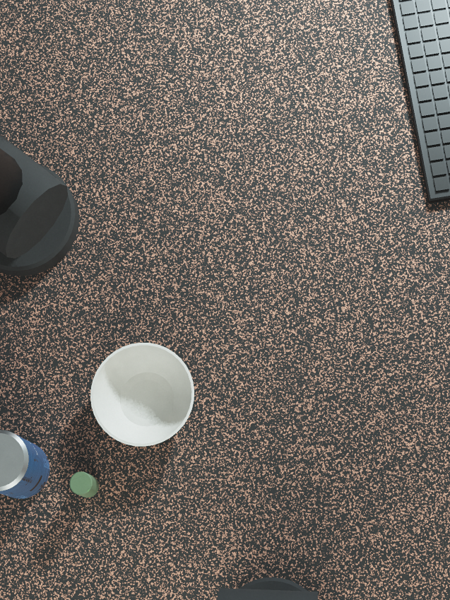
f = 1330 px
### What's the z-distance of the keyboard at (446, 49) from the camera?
1.61 metres.

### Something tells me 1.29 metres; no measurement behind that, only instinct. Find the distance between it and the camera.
1.61 metres.

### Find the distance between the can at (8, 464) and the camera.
1.43 metres.

